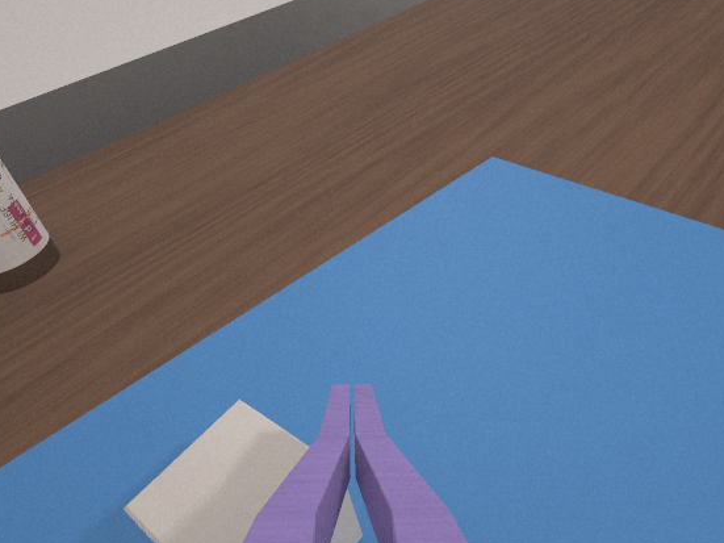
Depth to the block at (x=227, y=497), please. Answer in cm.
15 cm.

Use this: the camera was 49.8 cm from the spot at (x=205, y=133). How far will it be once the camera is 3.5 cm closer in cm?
That would be 46.3 cm.

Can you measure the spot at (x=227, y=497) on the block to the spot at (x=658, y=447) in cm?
I get 15.2 cm.

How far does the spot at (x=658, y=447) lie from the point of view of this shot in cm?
That's 19 cm.

